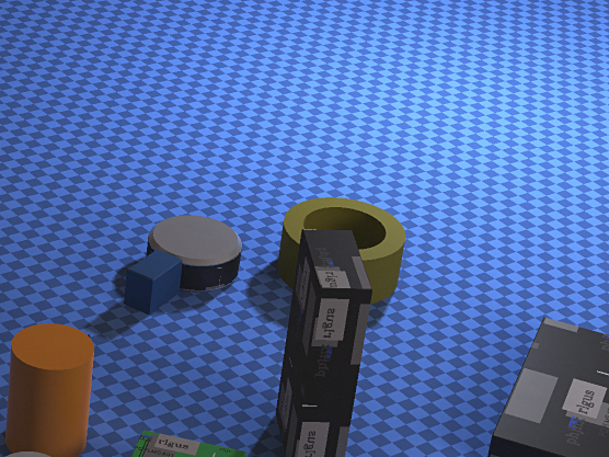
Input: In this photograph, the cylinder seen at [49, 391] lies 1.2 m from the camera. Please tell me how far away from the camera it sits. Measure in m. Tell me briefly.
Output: Based on your figure, 1.2 m.
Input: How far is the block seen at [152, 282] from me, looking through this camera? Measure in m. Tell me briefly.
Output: 1.37 m from the camera.
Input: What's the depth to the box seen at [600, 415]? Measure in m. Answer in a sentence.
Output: The depth is 1.31 m.
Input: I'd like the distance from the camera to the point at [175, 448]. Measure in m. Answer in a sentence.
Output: The camera is 1.22 m from the point at [175, 448].
